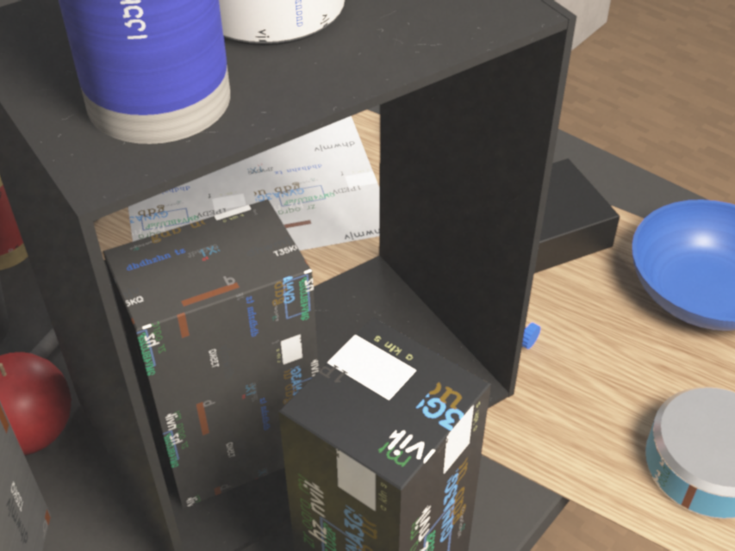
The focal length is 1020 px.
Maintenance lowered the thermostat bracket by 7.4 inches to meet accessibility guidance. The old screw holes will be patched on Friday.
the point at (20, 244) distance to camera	31.8 inches
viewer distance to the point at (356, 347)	19.7 inches
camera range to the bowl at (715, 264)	31.6 inches
